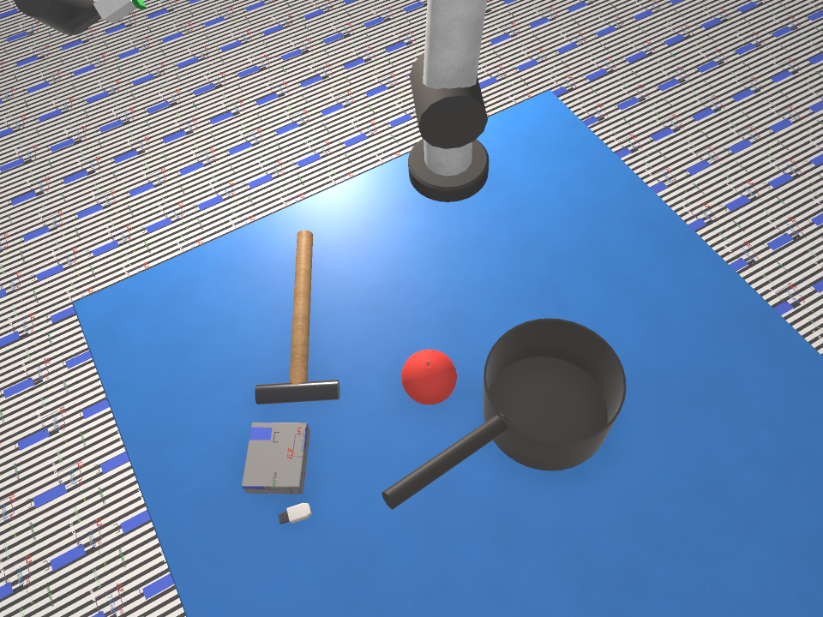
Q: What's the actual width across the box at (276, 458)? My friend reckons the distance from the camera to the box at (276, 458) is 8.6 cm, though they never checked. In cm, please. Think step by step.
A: Distance ≈ 90.0 cm
Opposite edges: (247, 454), (306, 461)
Apparent span = √((306 - 247)² + (461 - 454)²) = 59 px
Focal length ≈ 720 px
Real span = distance · apparent span / focal length = 90.0 · 59 / 720 = 7.4 cm
